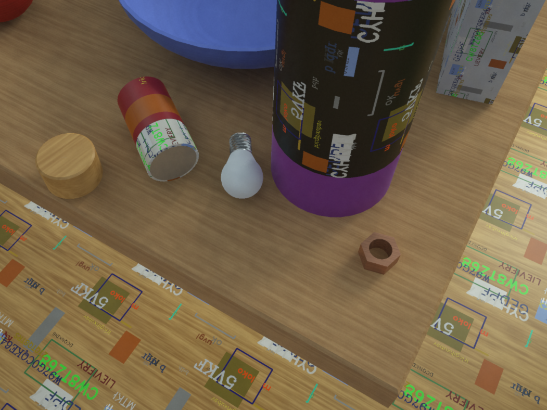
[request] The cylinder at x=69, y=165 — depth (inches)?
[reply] about 12.7 in
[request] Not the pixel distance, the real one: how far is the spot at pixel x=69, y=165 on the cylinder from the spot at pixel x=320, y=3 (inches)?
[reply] about 7.2 in
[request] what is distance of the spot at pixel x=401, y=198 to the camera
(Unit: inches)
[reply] about 13.5 in
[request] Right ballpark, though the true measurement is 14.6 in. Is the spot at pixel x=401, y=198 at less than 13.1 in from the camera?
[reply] no
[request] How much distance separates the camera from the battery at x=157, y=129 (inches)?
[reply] about 13.9 in
